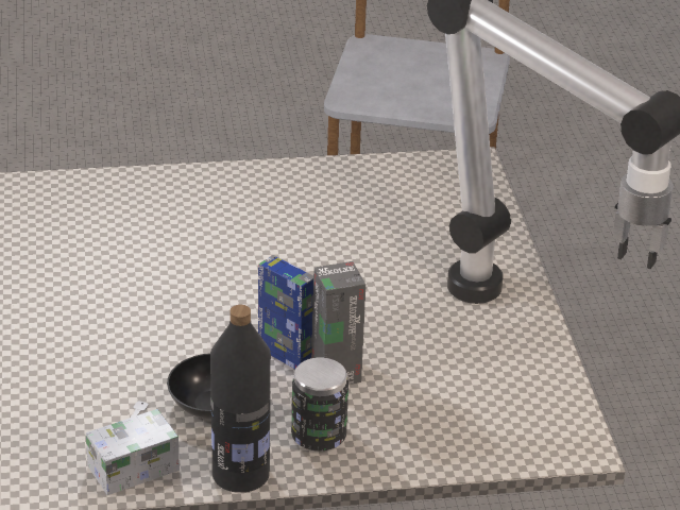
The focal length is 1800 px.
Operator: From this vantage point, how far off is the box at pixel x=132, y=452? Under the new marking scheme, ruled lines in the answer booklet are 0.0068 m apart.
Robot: 2.68 m
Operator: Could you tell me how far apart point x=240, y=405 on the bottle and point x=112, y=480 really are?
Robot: 0.24 m
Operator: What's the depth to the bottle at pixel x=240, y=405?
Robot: 2.62 m
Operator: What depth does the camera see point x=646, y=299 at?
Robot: 4.69 m
